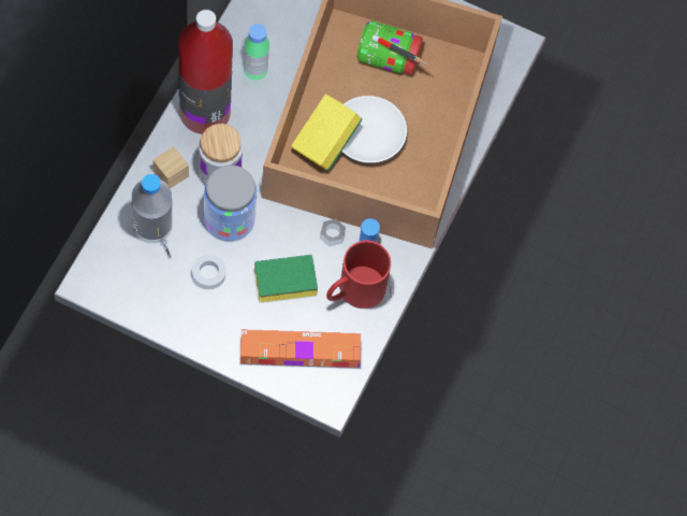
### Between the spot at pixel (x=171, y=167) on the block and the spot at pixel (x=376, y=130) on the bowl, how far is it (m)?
approximately 0.36 meters

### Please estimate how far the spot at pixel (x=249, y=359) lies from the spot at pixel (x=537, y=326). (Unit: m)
approximately 0.92 meters

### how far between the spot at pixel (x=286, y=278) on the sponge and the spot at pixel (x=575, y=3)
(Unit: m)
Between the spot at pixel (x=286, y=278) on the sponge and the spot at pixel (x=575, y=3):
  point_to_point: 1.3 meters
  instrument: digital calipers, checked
1.3 meters

